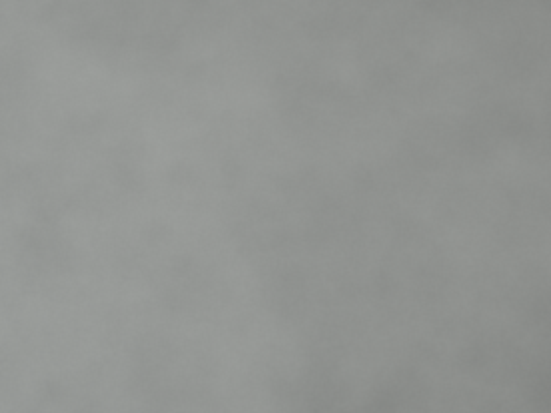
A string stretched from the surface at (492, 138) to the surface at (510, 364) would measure 7 centimeters.
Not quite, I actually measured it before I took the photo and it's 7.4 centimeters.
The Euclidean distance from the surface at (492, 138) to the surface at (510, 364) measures 7.4 centimeters.
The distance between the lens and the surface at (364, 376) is 28.2 centimeters.
